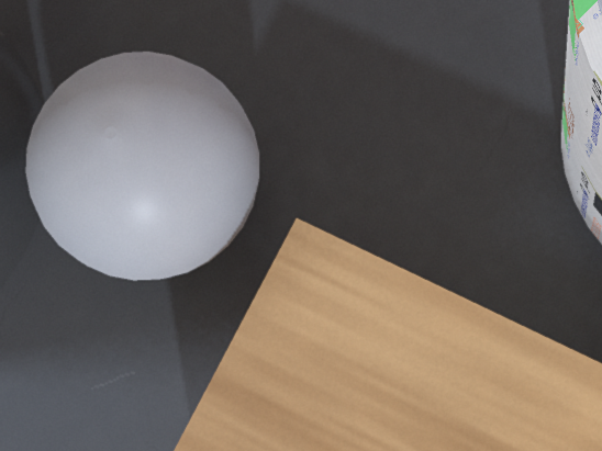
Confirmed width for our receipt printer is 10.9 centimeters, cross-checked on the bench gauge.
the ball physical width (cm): 4.3
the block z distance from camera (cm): 24.4
